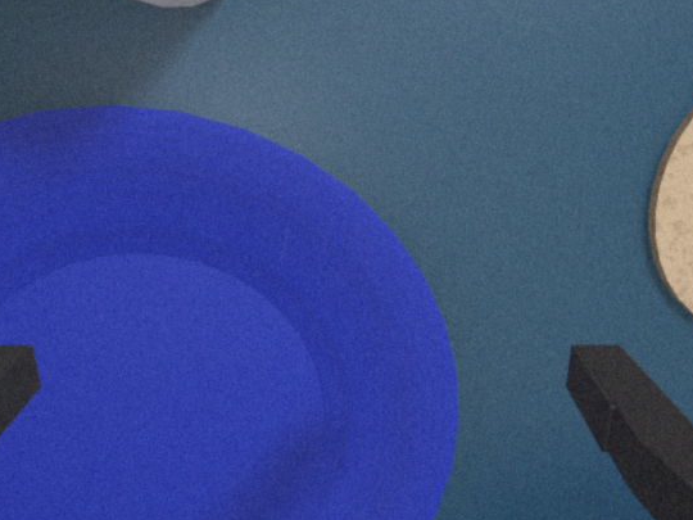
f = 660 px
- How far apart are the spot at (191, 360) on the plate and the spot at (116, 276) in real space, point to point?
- 3.4 cm
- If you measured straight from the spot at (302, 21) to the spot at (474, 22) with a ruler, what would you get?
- 5 cm
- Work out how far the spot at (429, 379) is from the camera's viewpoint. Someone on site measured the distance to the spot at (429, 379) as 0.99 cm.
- Roughly 20.6 cm. The 0.99 cm figure must have the wrong number or unit.
